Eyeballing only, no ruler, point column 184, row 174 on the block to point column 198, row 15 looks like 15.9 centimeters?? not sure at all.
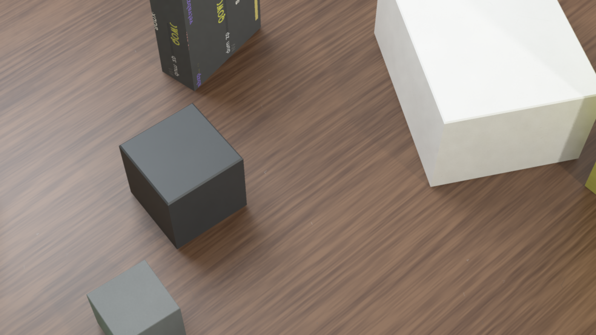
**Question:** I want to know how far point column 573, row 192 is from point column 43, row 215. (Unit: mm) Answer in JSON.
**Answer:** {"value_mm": 301}

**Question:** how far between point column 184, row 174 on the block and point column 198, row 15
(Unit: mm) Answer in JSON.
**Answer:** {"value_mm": 102}

